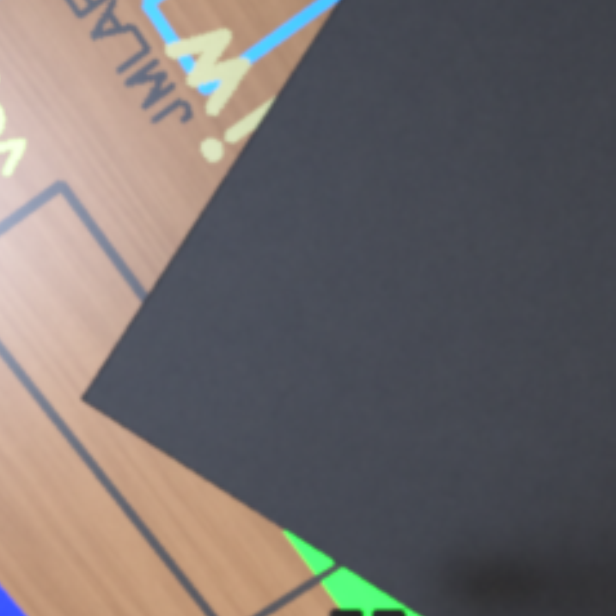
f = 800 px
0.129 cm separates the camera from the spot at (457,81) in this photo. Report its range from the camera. I think there's been a mix-up: it looks like 0.129 metres, not 0.129 cm.
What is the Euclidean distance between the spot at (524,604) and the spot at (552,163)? 0.077 metres.
